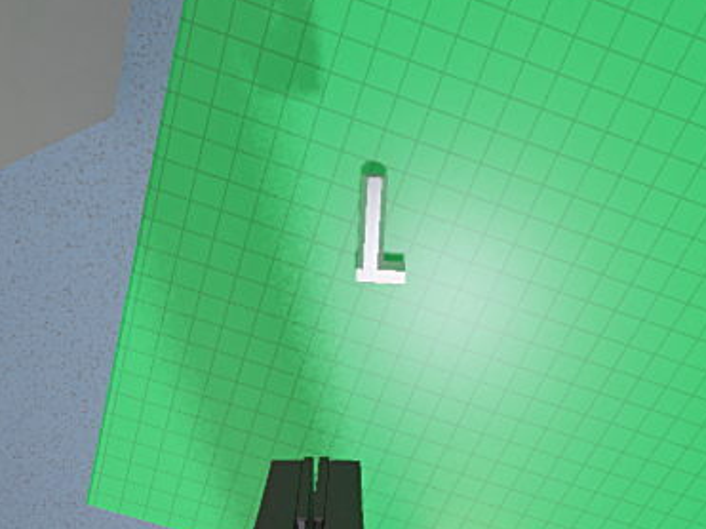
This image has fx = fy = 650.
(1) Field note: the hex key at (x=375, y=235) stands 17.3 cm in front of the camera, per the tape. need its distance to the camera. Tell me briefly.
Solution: 17.3 cm.
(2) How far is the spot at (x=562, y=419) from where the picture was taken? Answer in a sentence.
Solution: That's 19.9 cm.
